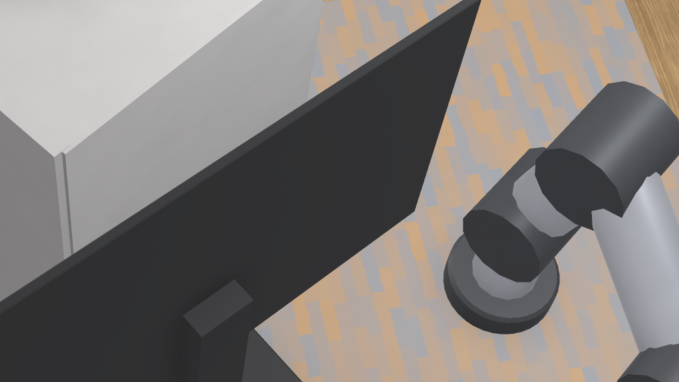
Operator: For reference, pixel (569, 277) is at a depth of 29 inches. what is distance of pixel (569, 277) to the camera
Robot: 29 inches
